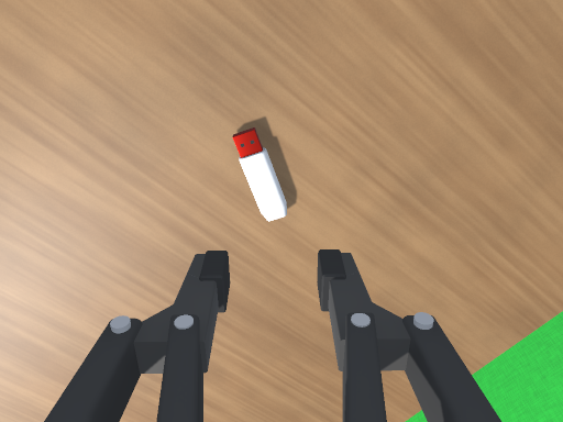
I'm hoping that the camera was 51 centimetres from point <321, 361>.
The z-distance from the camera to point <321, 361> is 31 centimetres.
